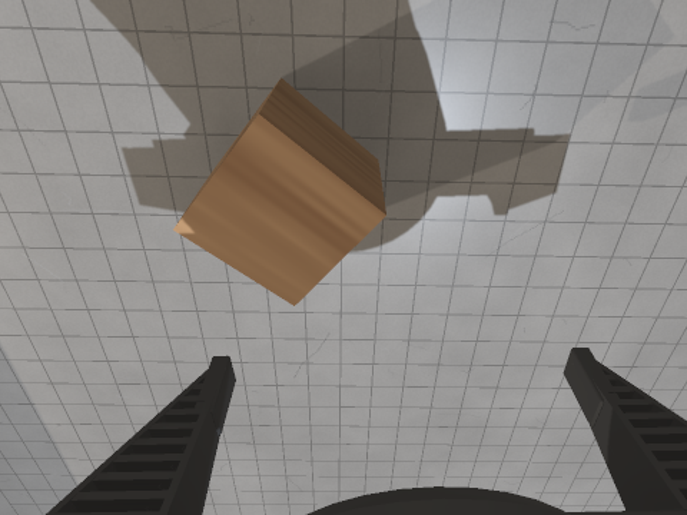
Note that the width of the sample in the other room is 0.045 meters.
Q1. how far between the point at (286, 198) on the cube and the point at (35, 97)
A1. 0.092 meters

